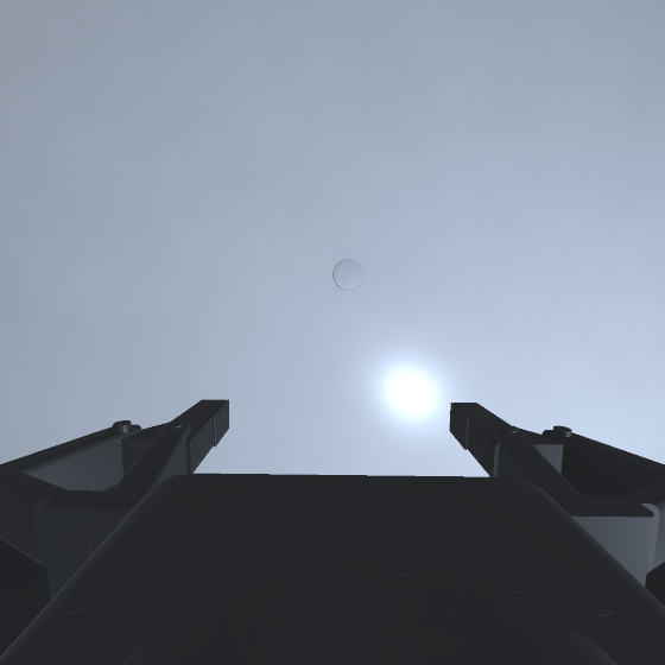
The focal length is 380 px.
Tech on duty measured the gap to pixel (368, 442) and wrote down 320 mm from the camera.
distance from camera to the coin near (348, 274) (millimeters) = 293
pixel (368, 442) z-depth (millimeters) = 320
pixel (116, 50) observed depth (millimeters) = 242
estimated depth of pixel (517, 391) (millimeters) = 344
